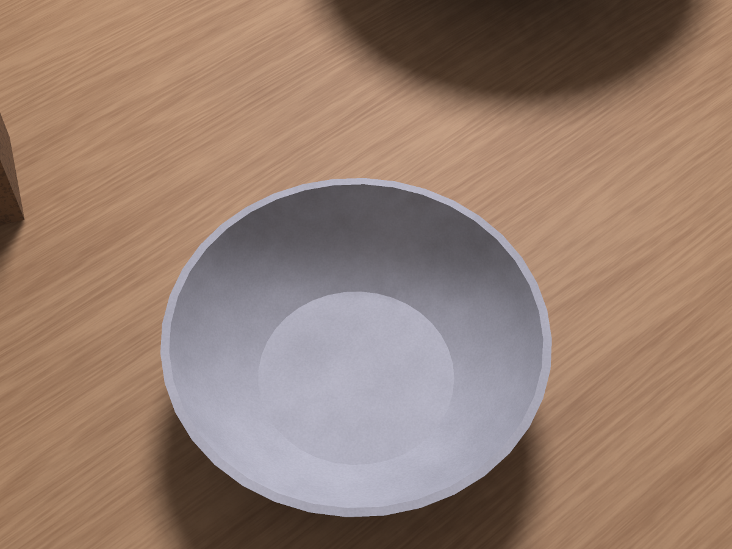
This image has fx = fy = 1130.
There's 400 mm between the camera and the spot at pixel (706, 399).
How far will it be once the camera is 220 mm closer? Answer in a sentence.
That would be 180 mm.
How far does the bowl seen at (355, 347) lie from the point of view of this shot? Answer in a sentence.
The depth of the bowl seen at (355, 347) is 406 mm.
